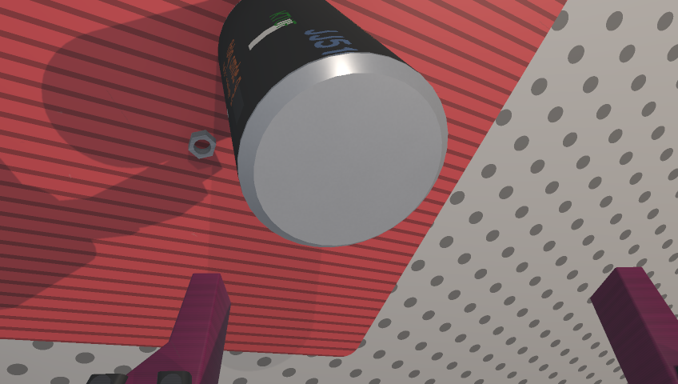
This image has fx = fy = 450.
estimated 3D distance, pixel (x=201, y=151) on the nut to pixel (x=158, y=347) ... 0.162 metres
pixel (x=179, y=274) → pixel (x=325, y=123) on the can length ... 0.207 metres
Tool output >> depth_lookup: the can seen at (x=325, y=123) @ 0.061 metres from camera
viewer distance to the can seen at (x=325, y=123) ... 0.061 metres
